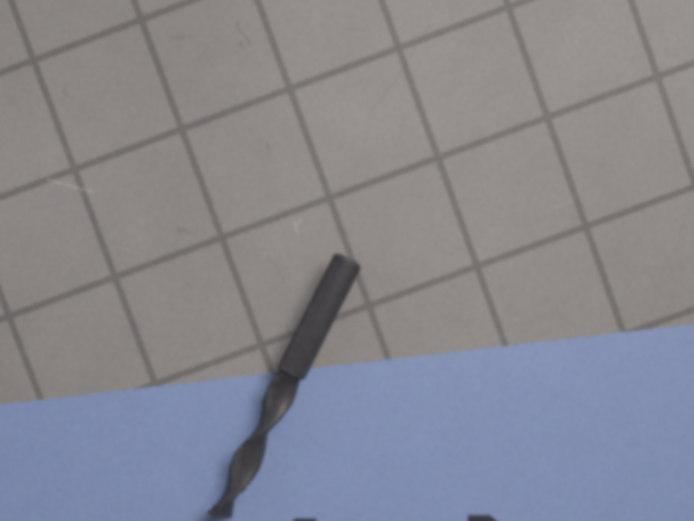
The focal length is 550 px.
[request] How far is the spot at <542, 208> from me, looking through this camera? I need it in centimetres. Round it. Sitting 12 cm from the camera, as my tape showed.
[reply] The camera depth at the spot at <542, 208> is 12 cm.
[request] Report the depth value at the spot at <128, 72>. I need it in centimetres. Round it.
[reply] The camera depth at the spot at <128, 72> is 12 cm.
